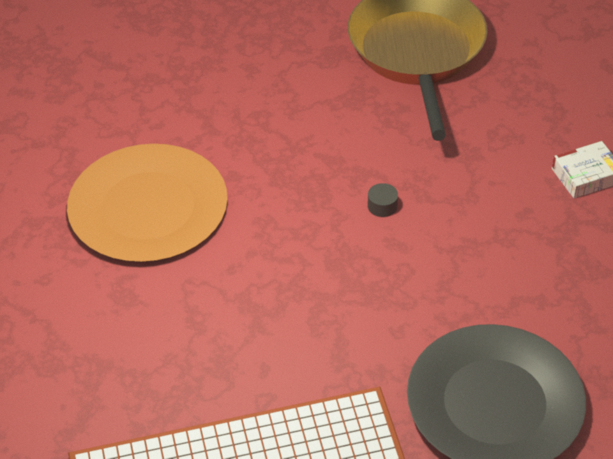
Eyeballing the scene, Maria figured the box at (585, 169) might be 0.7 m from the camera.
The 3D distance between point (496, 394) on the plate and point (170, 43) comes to 0.9 m.
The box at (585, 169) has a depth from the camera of 2.1 m.
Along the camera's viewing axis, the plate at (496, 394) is 1.9 m out.
